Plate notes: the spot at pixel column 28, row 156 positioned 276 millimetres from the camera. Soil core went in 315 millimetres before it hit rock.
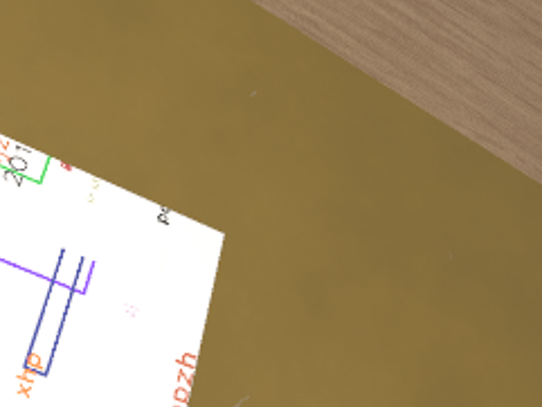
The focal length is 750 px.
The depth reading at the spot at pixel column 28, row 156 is 276 millimetres.
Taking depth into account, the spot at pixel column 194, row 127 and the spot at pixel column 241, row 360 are 119 millimetres apart.
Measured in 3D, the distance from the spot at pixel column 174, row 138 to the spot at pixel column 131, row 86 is 34 millimetres.
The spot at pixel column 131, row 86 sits 369 millimetres from the camera.
